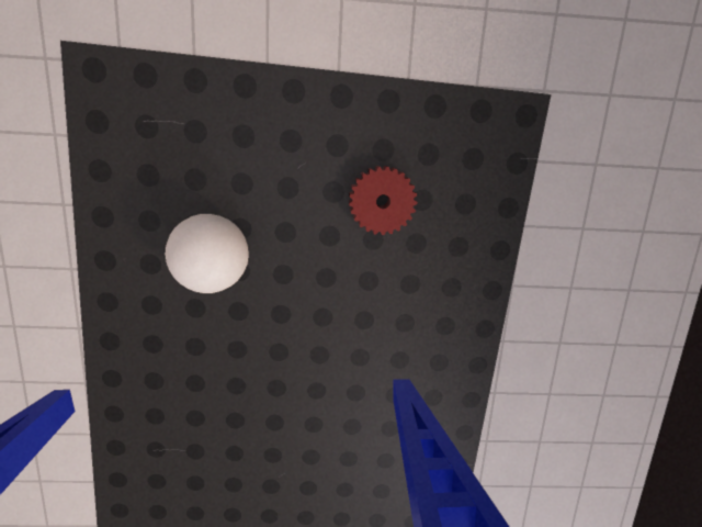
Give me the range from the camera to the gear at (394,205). 330 mm.
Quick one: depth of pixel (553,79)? 325 mm.
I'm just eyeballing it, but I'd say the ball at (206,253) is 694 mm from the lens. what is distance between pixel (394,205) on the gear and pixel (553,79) 148 mm.
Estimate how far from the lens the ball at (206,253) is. 292 mm.
